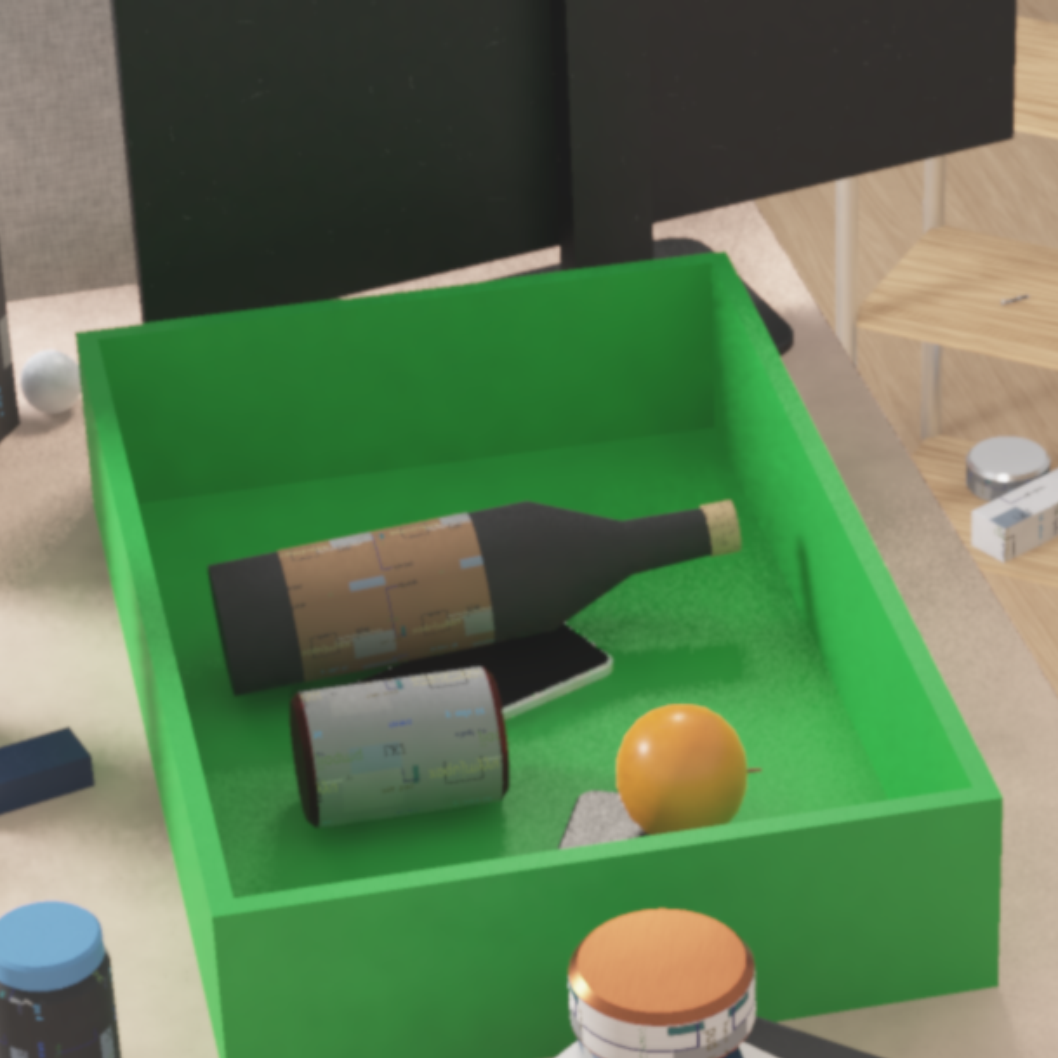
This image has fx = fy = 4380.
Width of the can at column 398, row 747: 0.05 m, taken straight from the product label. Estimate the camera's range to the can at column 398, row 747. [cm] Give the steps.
Physical span = 5.0 cm (as stated)
Endpoints: (390, 679), (409, 813)
Span in the image = √((409 - 390)² + (813 - 679)²) = 135 px
Depth = focal length × physical span / span in the image = 4380 × 5.0 / 135 = 162.2 cm
